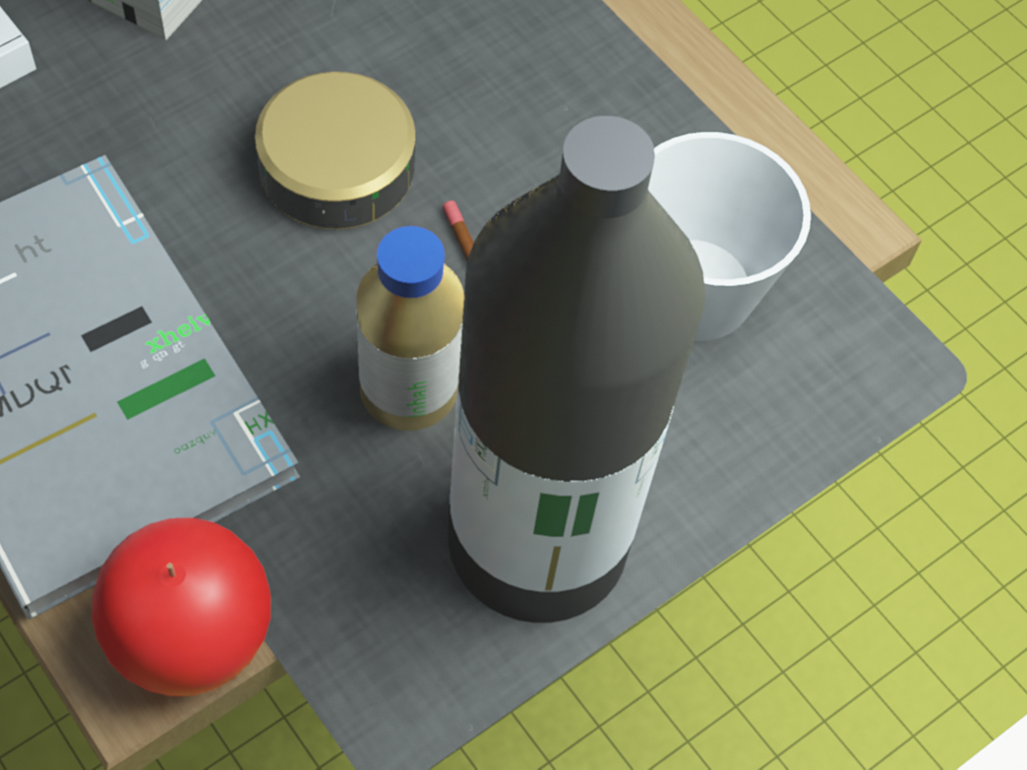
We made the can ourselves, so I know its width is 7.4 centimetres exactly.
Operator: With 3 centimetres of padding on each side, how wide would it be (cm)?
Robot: Going by the figure you gave, it's 13.4 centimetres.
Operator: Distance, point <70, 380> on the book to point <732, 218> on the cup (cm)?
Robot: Straight line: 31.3 centimetres.
